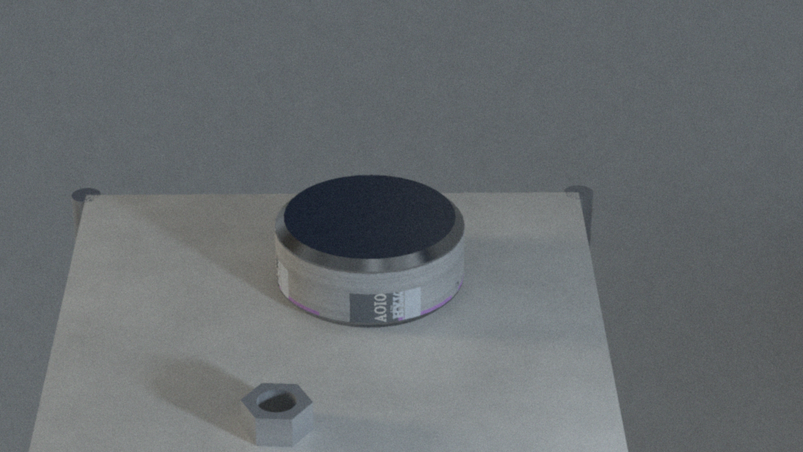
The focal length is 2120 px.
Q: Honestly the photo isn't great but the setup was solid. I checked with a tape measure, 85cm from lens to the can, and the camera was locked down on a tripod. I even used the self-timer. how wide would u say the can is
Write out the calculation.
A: Distance ≈ 85.0 cm (as stated)
Opposite edges: (275, 251), (463, 251)
Apparent size = 463 − 275 = 188 px
True size = distance × apparent size / focal length = 85.0 × 188 / 2120 = 7.5 cm
